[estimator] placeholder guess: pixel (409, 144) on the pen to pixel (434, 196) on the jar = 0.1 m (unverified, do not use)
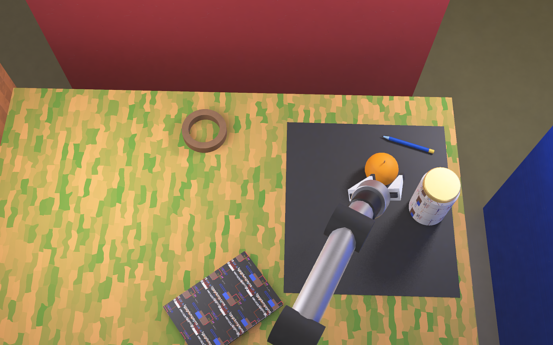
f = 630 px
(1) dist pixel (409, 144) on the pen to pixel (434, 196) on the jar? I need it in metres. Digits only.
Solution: 0.239
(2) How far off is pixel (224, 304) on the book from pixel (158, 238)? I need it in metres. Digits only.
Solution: 0.22
